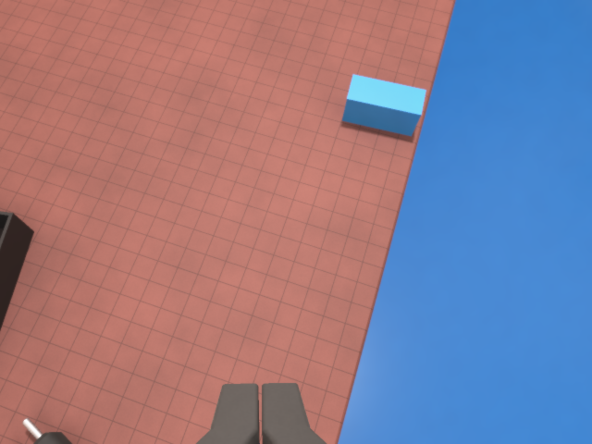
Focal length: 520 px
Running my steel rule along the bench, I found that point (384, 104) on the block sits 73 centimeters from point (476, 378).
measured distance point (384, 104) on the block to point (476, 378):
73 centimeters
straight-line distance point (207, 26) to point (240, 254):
15 centimeters
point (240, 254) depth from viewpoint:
26 centimeters
